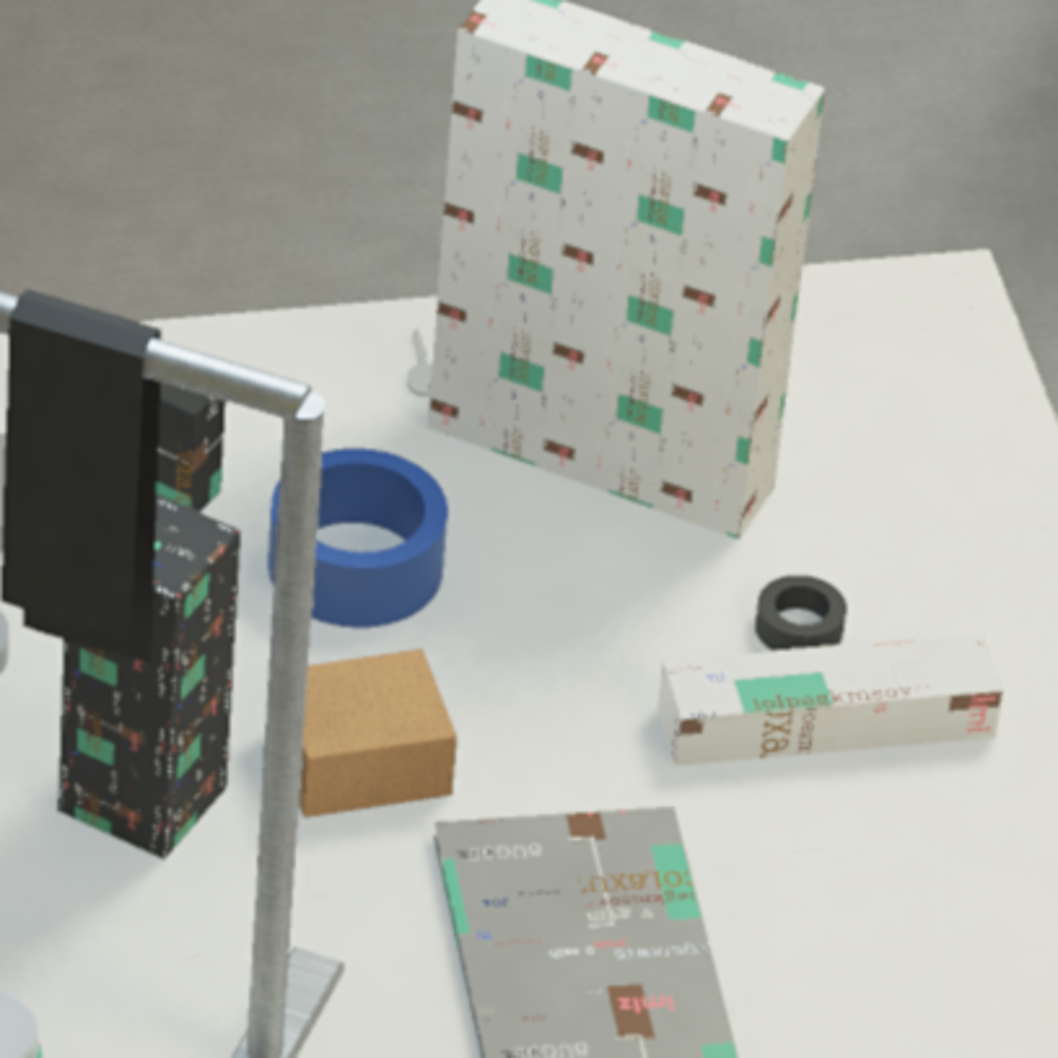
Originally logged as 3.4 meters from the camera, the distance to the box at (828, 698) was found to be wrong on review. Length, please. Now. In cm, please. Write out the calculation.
Depth ≈ 382.9 cm
Endpoints: (659, 714), (1000, 684)
Span in pixels = √((1000 - 659)² + (714 - 684)²) = 342 px
Focal length ≈ 6800 px
Physical span = depth · span in pixels / focal length = 382.9 · 342 / 6800 = 19.3 cm
